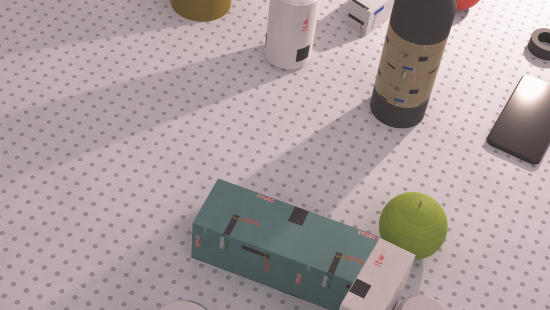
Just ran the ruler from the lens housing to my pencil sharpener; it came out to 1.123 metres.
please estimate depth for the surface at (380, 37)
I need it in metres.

1.361

